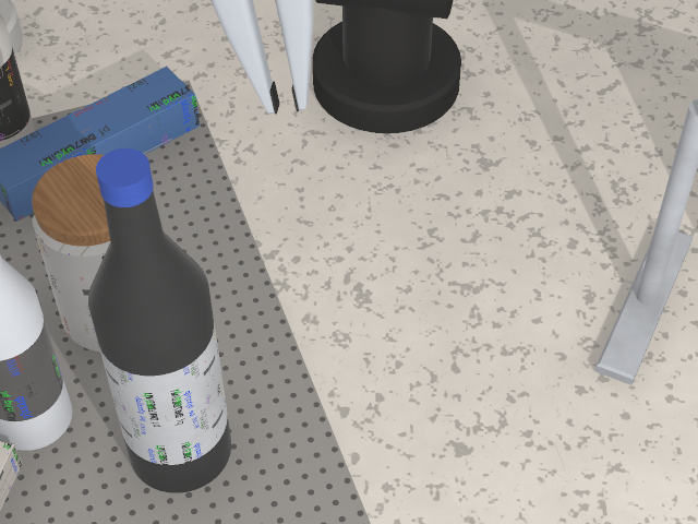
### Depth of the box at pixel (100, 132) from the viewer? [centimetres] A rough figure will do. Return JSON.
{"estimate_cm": 109}

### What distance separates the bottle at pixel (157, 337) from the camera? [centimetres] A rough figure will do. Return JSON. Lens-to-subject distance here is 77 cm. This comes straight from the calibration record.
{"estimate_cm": 77}

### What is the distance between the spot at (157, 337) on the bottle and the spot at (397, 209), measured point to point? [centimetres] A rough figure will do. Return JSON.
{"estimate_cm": 37}

